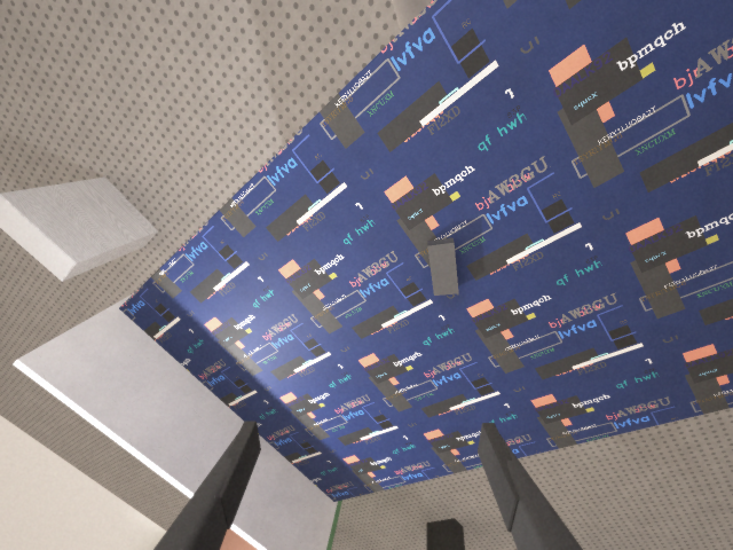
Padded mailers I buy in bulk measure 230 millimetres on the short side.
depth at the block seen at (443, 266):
385 millimetres.
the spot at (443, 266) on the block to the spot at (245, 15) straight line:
1287 millimetres.
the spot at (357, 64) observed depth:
1088 millimetres.
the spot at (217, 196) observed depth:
1426 millimetres.
